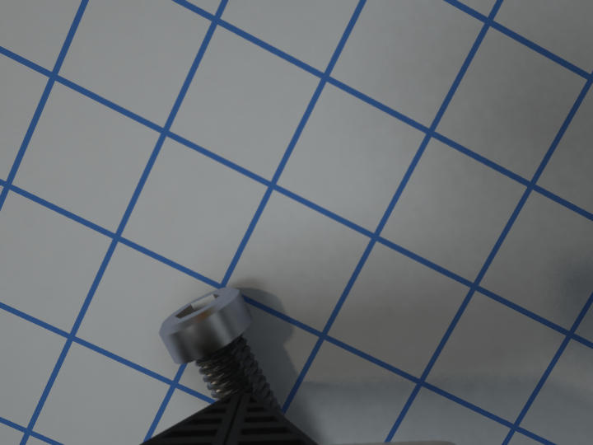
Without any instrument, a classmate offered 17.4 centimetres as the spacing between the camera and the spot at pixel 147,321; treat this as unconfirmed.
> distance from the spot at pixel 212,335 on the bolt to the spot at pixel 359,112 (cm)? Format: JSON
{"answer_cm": 9.5}
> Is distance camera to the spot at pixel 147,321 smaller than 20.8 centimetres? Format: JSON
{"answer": true}
